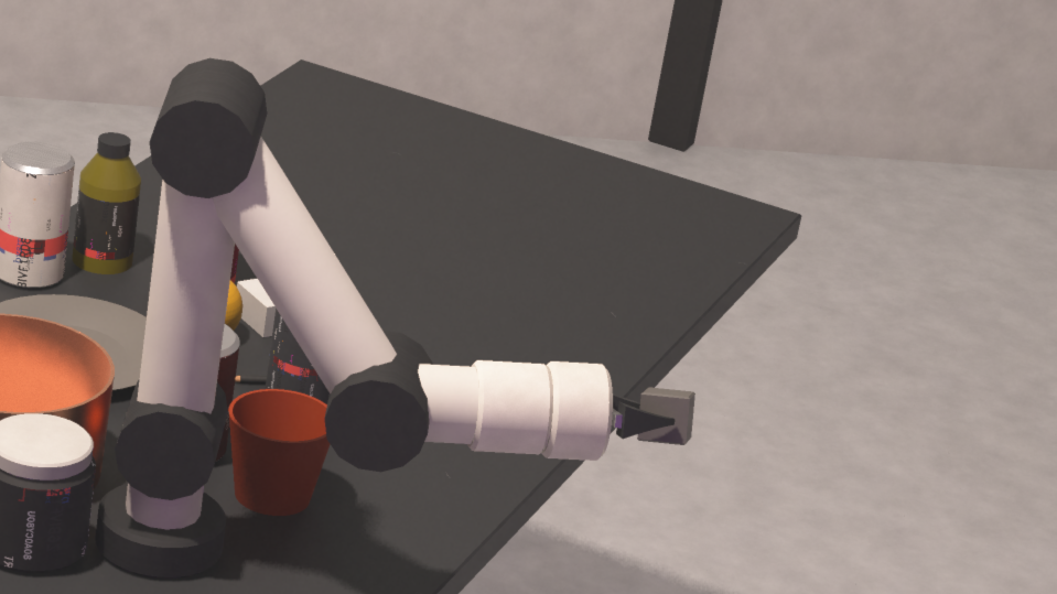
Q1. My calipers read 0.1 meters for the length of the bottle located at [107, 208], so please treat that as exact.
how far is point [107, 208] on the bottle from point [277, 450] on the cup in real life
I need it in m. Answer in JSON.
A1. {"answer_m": 0.33}

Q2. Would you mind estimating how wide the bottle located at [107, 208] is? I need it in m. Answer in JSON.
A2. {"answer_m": 0.04}

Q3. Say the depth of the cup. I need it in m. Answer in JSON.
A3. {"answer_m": 1.86}

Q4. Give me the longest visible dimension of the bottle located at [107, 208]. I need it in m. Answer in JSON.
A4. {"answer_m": 0.1}

